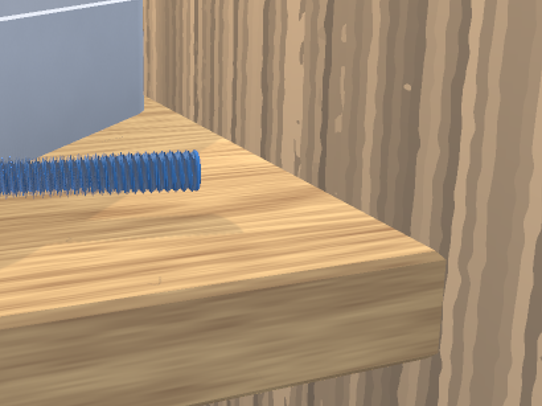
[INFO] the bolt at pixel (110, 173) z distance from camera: 9.8 in.
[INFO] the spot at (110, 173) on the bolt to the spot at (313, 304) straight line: 2.7 in.
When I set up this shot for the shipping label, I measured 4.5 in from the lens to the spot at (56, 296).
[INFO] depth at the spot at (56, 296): 4.5 in.
